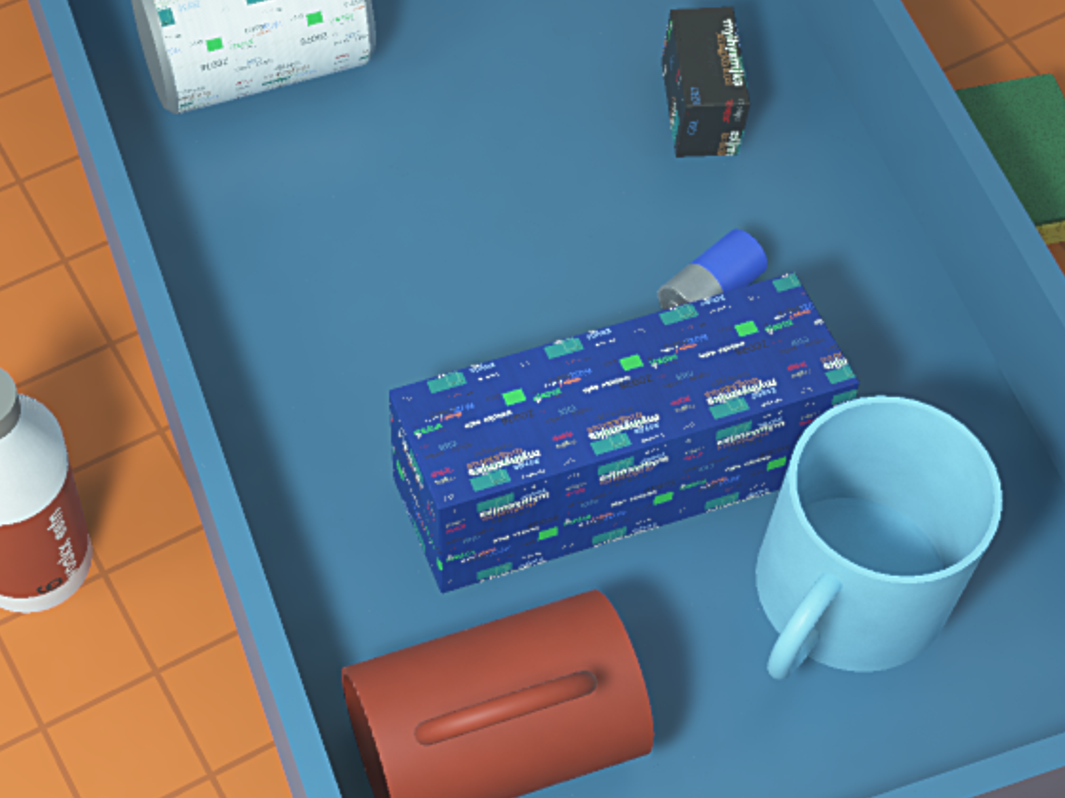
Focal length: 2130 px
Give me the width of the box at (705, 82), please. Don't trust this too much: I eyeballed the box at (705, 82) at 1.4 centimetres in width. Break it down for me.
Distance from the camera: about 106.6 cm
Endpoints: (665, 88), (744, 76)
Size in the image = sqrt((744 - 665)^2 + (88 - 76)^2) = 80 px
Physical size = distance from the camera * size in the image / focal length = 106.6 * 80 / 2130 = 4.0 cm
